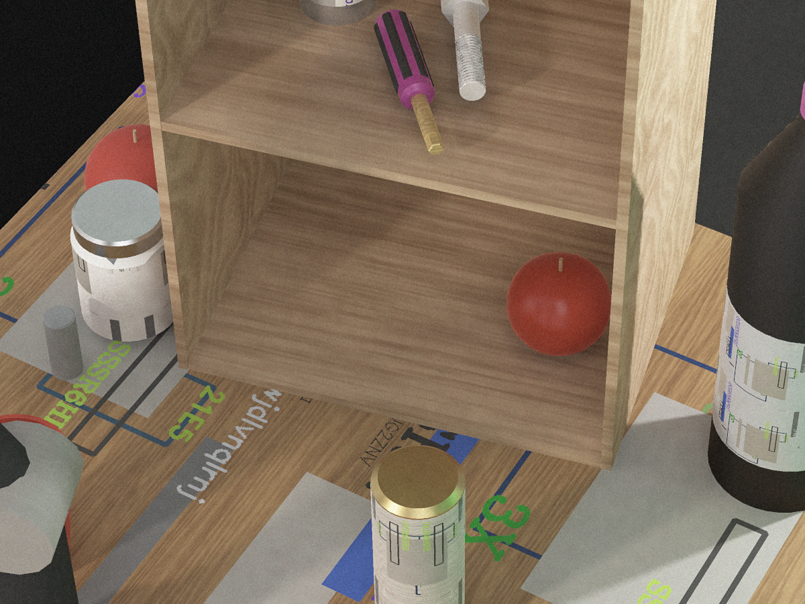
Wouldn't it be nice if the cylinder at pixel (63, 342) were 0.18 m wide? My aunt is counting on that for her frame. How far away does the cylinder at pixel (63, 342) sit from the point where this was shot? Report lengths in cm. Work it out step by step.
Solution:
Physical size: about 2.0 cm
Edge pixels: (47, 345), (78, 340)
Apparent size = sqrt((78 - 47)^2 + (345 - 340)^2) = 31 px
Focal length: about 2560 px
Distance = focal length * physical size / apparent size = 2560 * 2.0 / 31 = 165.2 cm
